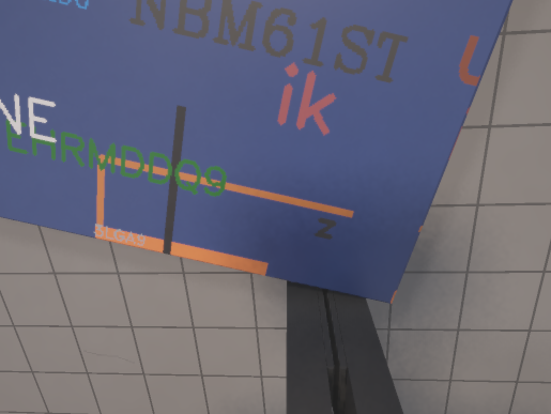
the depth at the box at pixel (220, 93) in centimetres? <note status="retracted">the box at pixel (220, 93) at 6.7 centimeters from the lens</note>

~7.8 centimeters.

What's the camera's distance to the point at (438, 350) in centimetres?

~14.5 centimeters.

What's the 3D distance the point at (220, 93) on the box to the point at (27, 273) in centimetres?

~12.2 centimeters.

